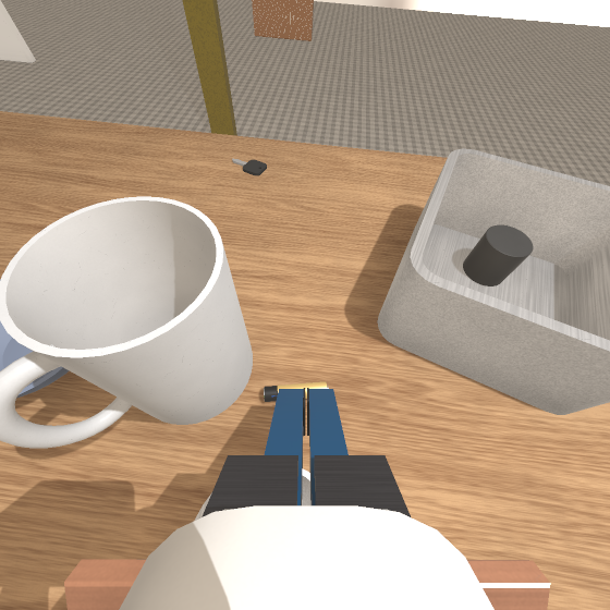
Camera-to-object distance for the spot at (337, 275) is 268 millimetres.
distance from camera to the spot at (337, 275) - 268 millimetres
